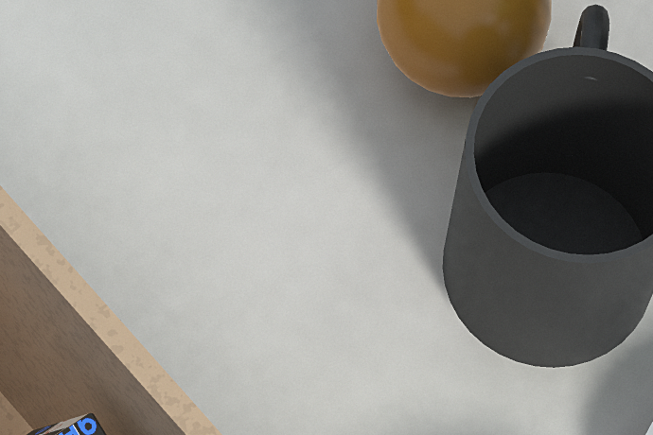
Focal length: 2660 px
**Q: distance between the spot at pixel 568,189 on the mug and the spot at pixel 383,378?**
105 mm

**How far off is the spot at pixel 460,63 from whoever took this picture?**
998 mm

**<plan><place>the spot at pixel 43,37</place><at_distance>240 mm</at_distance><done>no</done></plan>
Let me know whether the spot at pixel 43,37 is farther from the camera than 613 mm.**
yes

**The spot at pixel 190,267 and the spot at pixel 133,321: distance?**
30 mm

